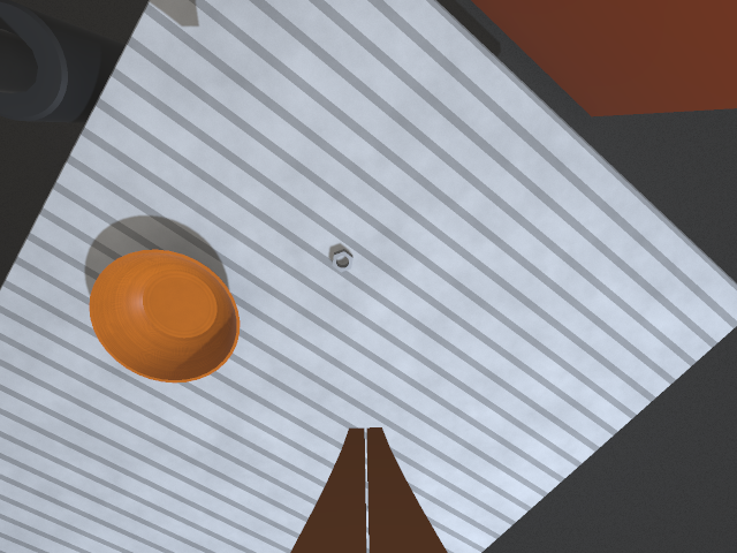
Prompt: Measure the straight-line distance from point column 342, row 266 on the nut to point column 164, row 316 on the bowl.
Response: 19.3 centimetres

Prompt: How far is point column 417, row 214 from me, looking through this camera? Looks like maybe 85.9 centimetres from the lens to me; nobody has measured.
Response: 40.8 centimetres

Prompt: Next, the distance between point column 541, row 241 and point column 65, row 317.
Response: 49.8 centimetres

